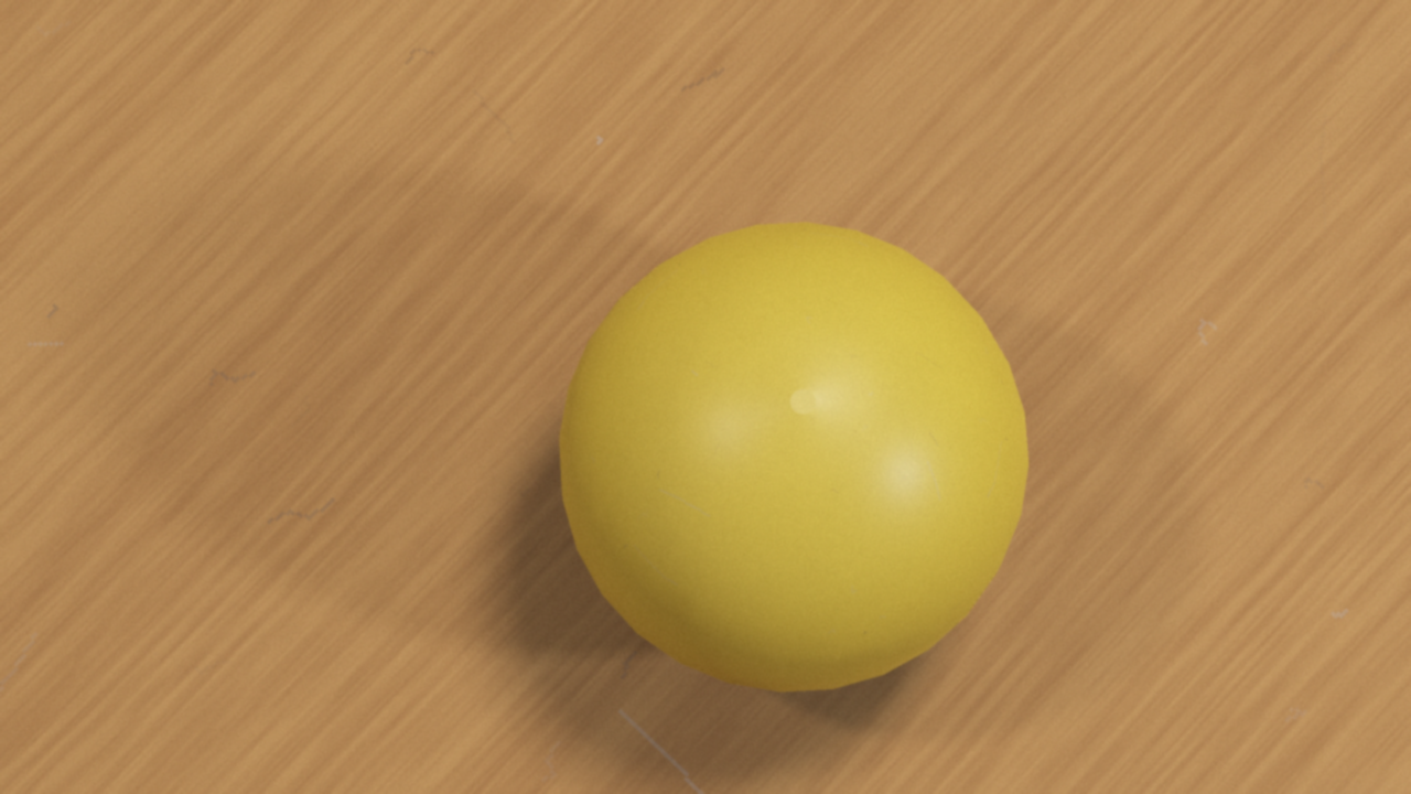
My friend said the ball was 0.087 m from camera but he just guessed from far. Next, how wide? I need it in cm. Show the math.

Distance ≈ 51.7 cm
Endpoints: (589, 571), (997, 343)
Apparent size = √((997 - 589)² + (571 - 343)²) = 467 px
Focal length ≈ 3700 px
Actual size = distance × apparent size / focal length = 51.7 × 467 / 3700 = 6.5 cm
